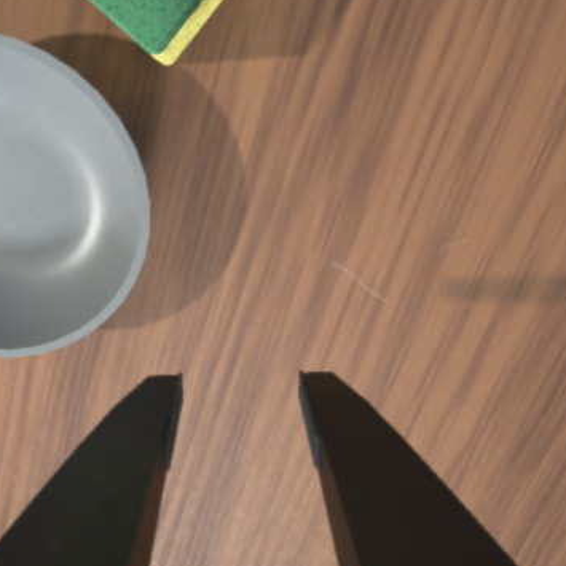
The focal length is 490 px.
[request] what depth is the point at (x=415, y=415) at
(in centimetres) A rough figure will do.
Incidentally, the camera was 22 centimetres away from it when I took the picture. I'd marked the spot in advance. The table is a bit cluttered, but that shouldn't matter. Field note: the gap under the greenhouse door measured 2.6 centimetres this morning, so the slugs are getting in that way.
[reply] 22 centimetres
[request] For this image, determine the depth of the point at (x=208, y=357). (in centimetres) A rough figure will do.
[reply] About 20 centimetres
